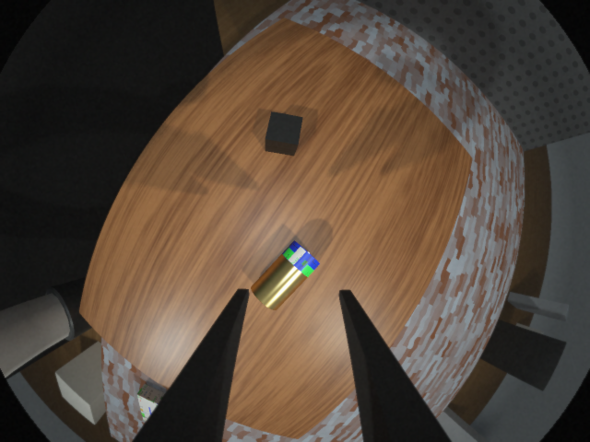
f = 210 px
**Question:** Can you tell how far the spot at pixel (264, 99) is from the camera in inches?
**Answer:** approximately 8.1 inches

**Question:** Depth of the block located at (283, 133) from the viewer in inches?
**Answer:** approximately 7 inches

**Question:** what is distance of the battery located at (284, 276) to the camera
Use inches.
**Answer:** approximately 6.7 inches

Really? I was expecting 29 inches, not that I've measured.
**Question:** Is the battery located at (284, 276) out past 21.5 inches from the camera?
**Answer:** no

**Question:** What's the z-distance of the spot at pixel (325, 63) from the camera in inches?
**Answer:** approximately 8.6 inches

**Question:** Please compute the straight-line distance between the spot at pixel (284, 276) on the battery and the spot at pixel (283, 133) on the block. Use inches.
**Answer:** approximately 5 inches

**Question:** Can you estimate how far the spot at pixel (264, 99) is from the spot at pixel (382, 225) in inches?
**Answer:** approximately 7.8 inches

